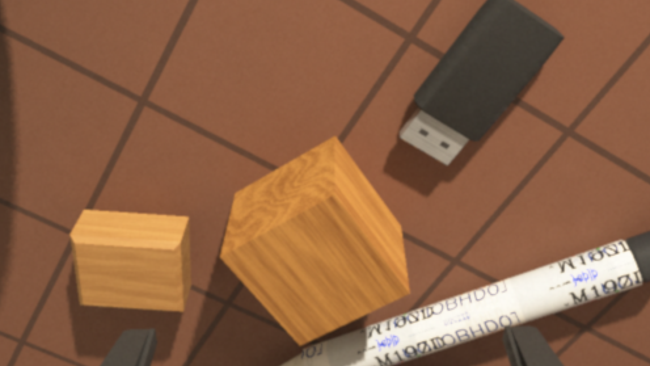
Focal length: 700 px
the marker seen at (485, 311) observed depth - 18.7 centimetres
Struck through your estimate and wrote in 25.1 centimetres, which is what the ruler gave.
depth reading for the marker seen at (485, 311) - 25.1 centimetres
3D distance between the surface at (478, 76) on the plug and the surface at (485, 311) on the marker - 8.9 centimetres
